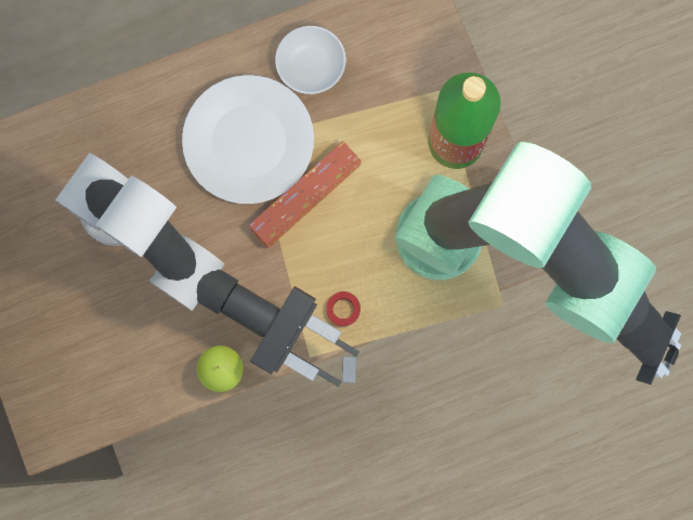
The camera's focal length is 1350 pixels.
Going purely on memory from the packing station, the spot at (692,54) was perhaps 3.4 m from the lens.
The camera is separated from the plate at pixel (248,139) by 2.11 m.
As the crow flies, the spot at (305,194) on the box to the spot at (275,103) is 0.16 m.
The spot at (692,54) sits 3.01 m from the camera.
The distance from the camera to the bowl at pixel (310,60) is 2.13 m.
